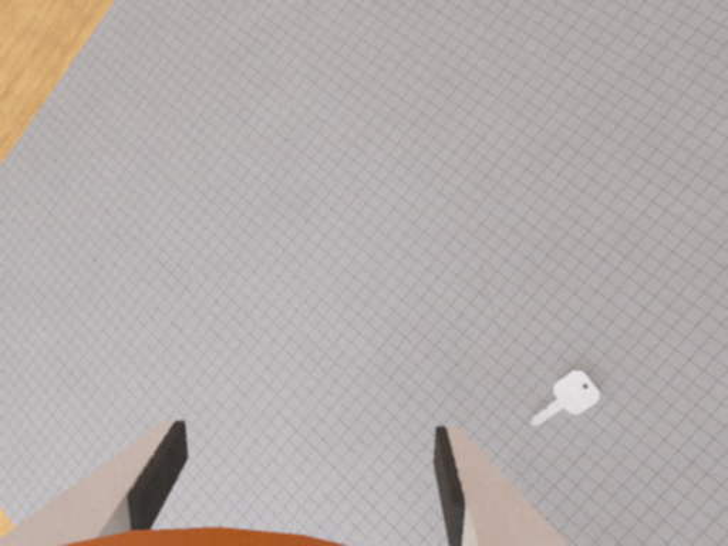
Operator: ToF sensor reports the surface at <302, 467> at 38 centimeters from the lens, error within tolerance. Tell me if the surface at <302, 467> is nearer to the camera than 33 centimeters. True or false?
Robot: False
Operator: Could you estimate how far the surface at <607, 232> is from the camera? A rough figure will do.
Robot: 34 centimeters.
